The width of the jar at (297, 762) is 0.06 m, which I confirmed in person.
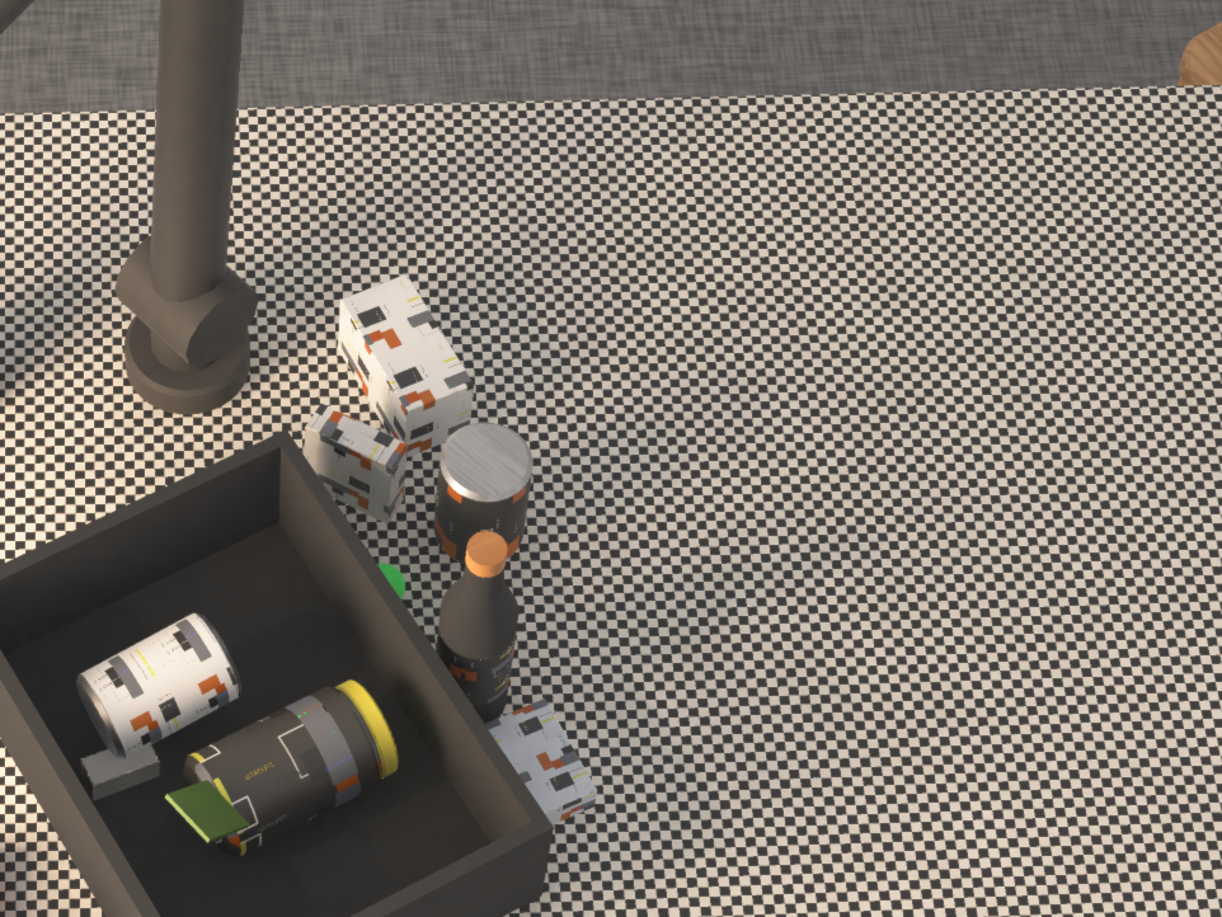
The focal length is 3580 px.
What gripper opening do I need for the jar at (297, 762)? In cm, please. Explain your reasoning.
Actual size = 6.0 cm (given)
So the width is 6.0 cm.
